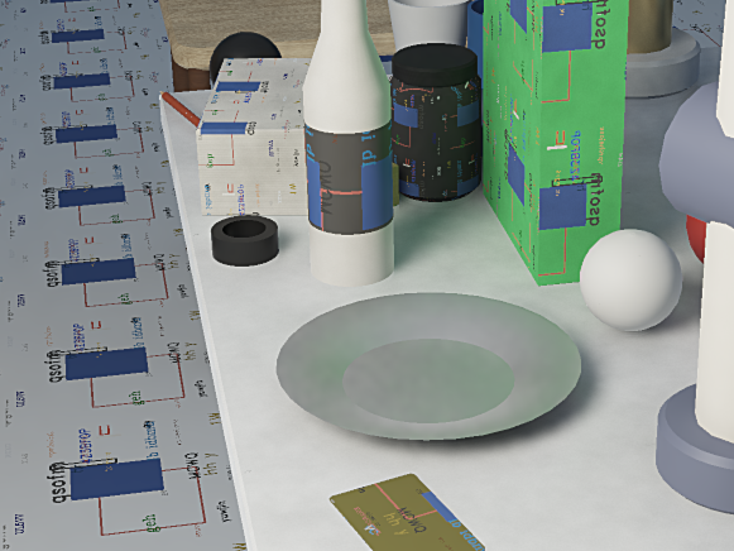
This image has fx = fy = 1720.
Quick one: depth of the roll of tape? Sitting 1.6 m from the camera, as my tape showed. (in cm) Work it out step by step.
Distance = 160.0 cm (your figure)
Answer: 160.0 cm
